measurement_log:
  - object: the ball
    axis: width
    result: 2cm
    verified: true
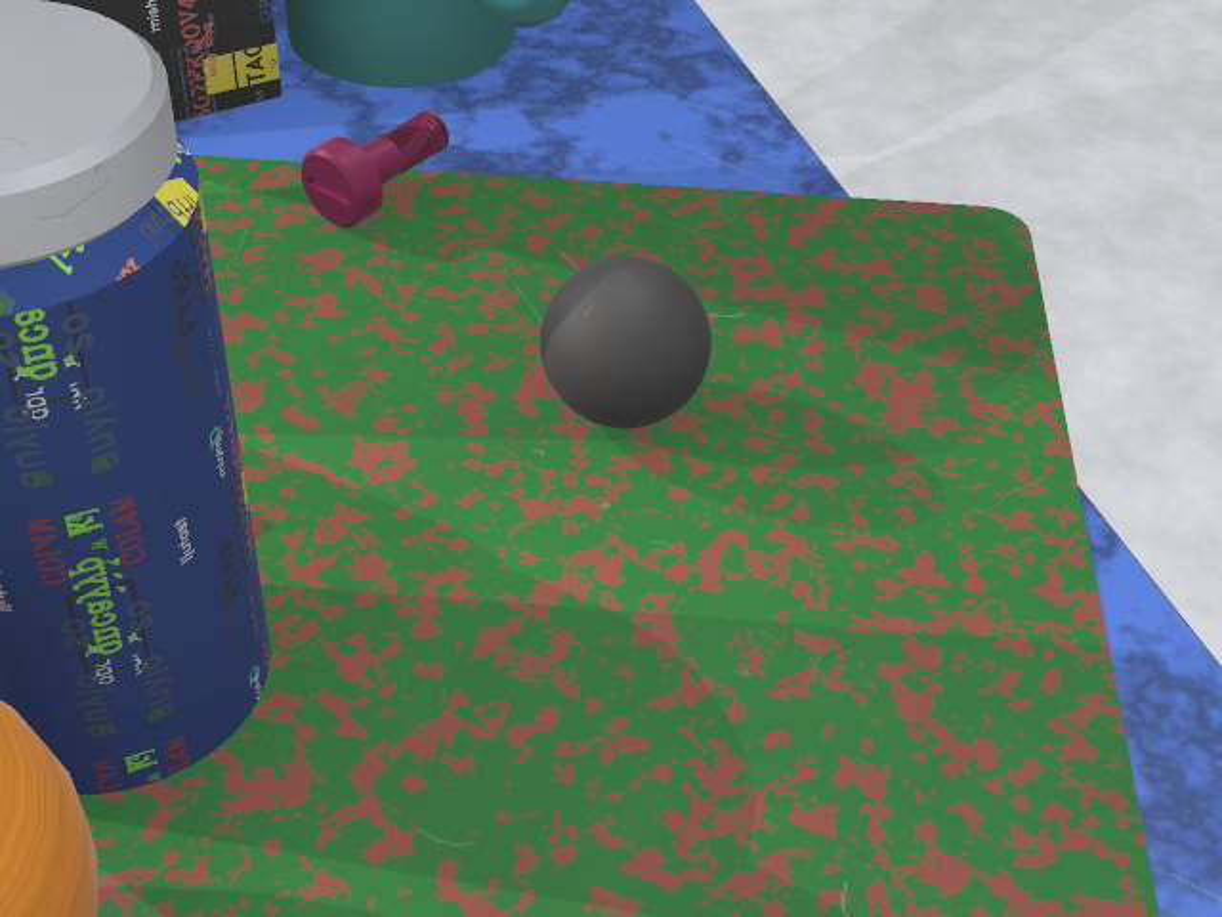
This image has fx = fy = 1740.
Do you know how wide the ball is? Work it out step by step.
Actual span ≈ 2.0 cm (your figure)
Answer: 2.0 cm
